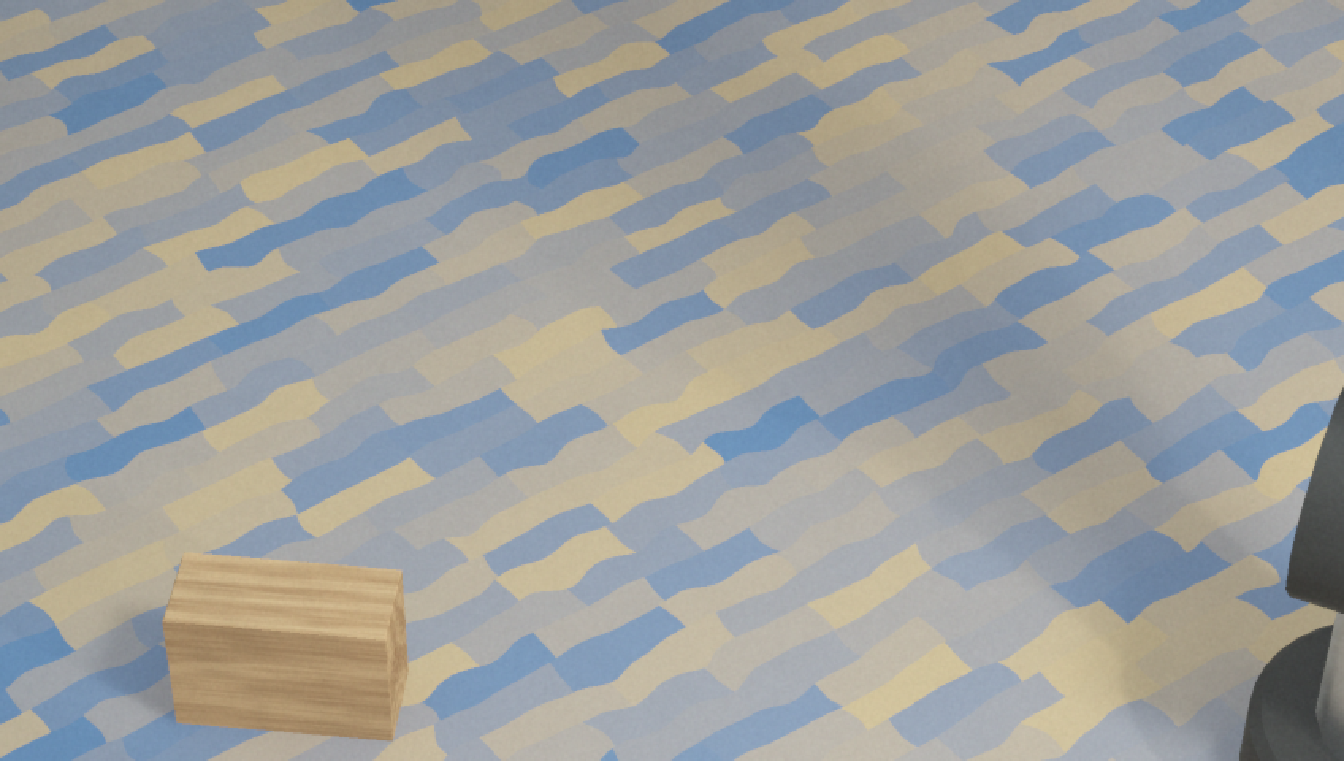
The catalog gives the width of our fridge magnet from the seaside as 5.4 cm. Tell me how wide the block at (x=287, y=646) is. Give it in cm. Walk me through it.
Depth ≈ 115.6 cm
Edge pixels: (166, 636), (406, 656)
Span in the image = sqrt((406 - 166)^2 + (656 - 636)^2) = 241 px
Focal length ≈ 3160 px
Actual span = depth * span in the image / focal length = 115.6 * 241 / 3160 = 8.8 cm
